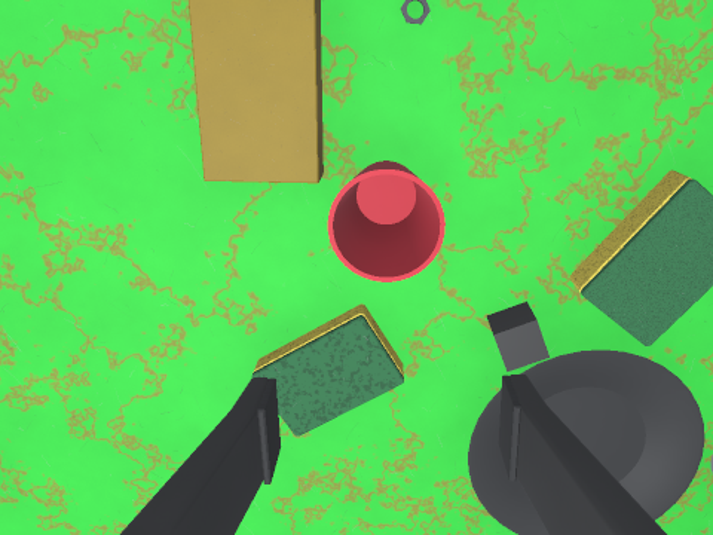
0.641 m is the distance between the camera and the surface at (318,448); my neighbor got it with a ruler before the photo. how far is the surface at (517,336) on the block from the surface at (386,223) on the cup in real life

approximately 0.156 m

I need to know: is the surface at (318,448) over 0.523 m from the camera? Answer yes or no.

yes

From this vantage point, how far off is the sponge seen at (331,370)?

approximately 0.569 m

